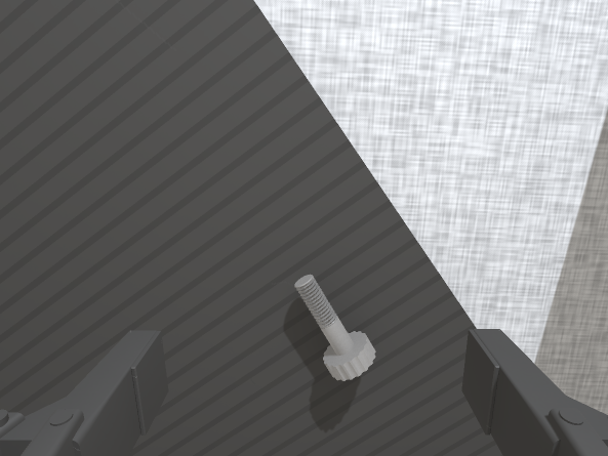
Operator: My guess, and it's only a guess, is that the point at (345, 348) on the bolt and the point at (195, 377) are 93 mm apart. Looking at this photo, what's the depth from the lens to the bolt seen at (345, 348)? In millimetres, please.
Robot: around 181 mm
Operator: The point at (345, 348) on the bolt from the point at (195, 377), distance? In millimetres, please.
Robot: around 81 mm
